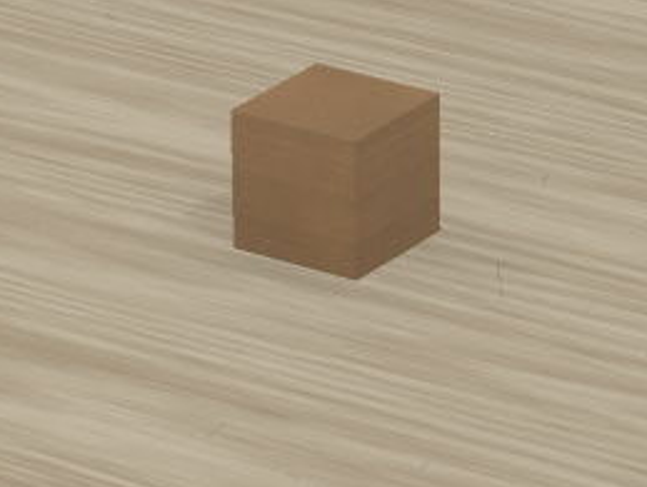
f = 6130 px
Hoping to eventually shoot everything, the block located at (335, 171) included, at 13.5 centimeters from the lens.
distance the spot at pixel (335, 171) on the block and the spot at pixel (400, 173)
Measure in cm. 1.7
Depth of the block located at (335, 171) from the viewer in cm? 120.6
